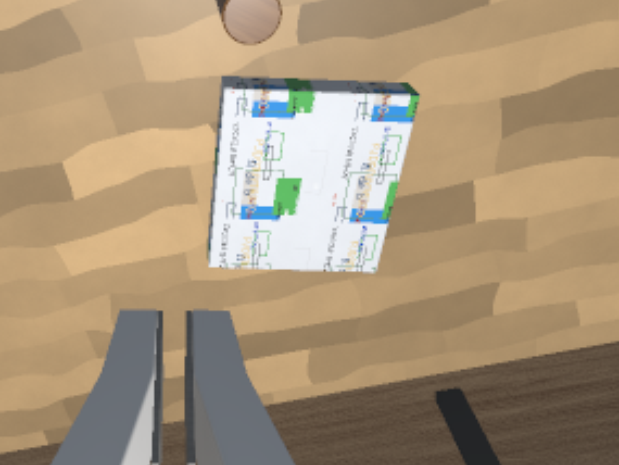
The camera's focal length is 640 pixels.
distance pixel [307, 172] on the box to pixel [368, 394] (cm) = 148
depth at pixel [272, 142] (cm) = 45.8
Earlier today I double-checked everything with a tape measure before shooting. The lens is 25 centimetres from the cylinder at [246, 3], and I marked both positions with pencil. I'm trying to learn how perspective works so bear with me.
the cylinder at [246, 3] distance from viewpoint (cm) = 25
